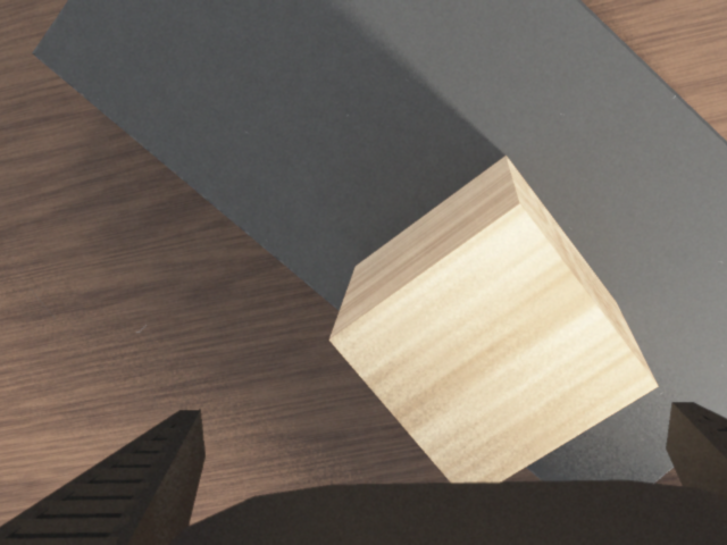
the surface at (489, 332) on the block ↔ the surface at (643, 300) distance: 66 millimeters.
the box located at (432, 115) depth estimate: 209 millimeters.
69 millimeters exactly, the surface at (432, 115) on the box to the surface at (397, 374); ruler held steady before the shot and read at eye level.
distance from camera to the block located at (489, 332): 173 millimeters.
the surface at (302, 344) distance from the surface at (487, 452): 132 millimeters.
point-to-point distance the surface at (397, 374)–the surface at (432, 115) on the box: 69 millimeters.
